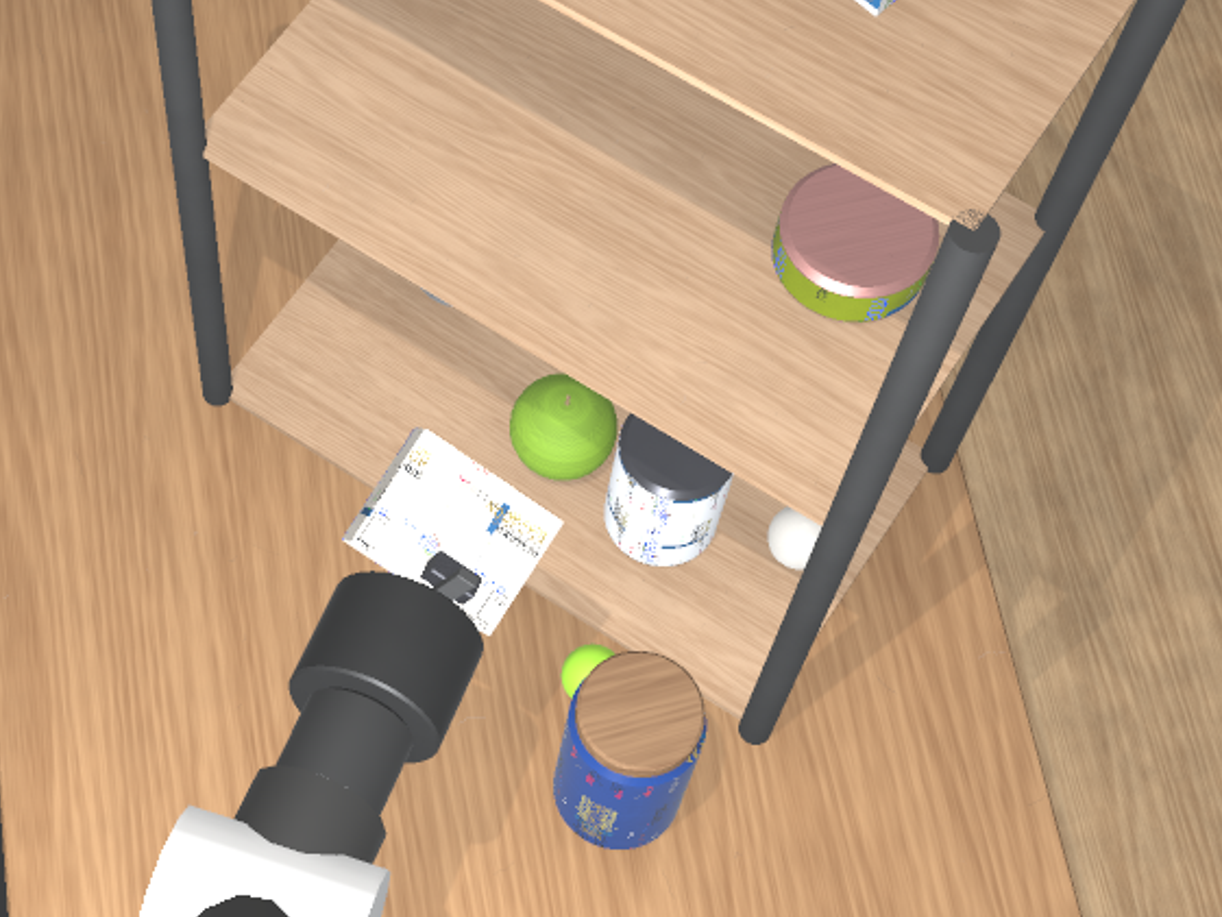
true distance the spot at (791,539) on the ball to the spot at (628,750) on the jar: 0.24 m
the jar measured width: 0.07 m
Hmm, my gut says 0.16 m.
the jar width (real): 0.07 m
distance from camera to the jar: 1.36 m
